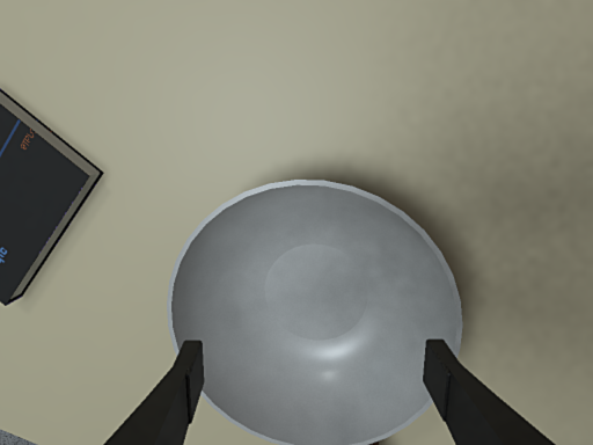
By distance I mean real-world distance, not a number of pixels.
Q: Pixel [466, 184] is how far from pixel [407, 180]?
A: 3.7 cm
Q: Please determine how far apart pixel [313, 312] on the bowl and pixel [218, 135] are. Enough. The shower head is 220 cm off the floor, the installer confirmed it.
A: 14 cm
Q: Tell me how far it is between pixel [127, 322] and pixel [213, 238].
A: 12.4 cm
